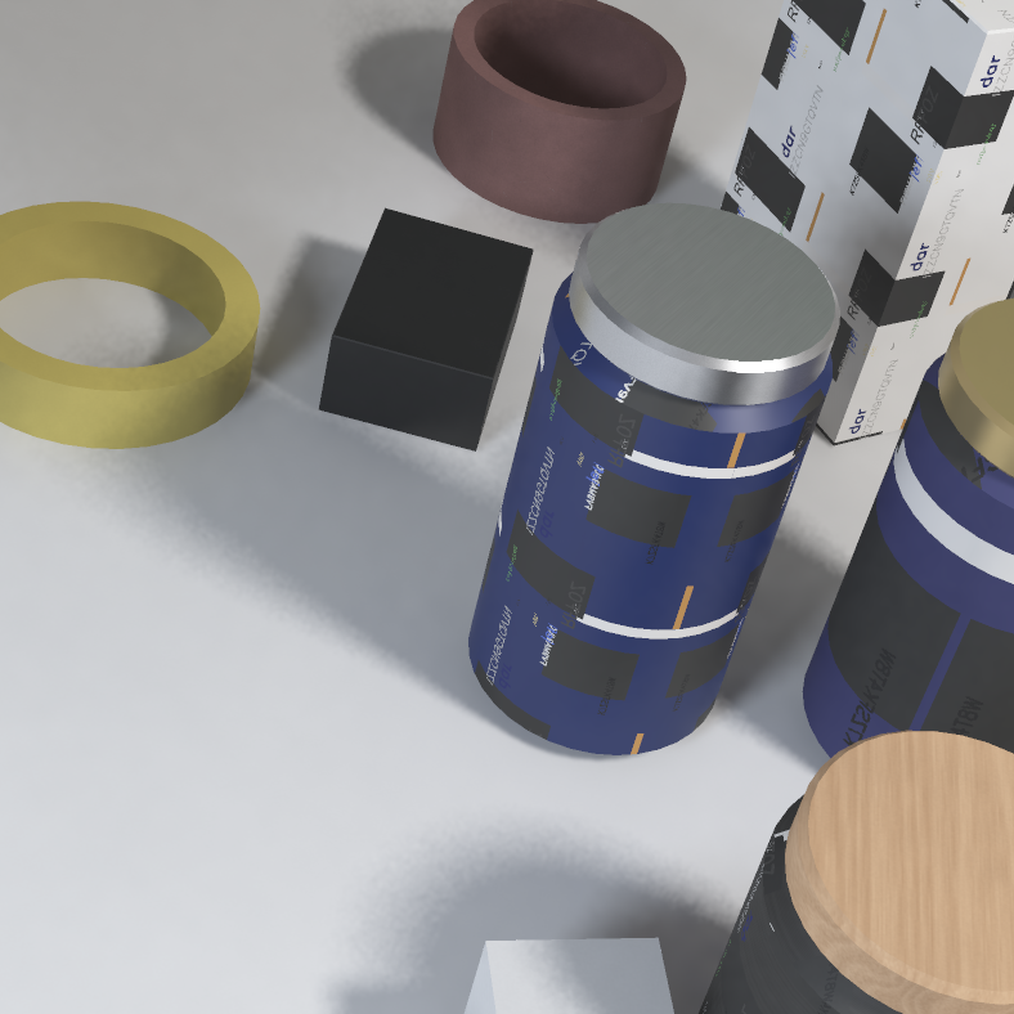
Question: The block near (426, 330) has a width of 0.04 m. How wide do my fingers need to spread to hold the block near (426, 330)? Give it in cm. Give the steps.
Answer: Actual size ≈ 4.0 cm, as given
Answer: 4.0 cm
